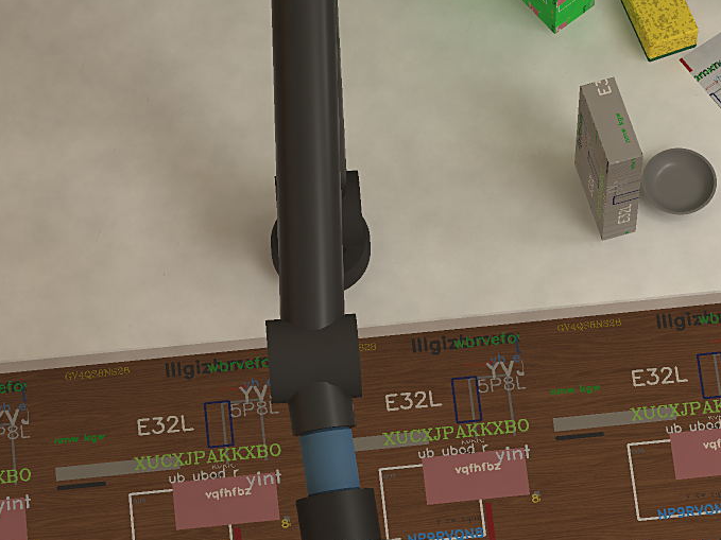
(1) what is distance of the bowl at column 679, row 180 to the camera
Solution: around 4.54 metres
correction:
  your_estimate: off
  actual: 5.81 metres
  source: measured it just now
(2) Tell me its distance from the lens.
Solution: 5.81 metres
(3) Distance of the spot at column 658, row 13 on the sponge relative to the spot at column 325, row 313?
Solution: around 0.93 metres
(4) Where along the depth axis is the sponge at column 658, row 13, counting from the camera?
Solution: around 5.87 metres
